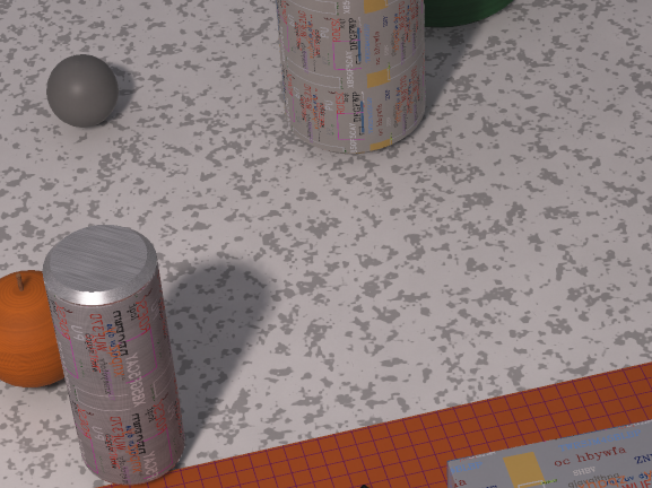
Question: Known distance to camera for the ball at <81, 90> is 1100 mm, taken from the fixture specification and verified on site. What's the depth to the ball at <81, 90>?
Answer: 1100 mm

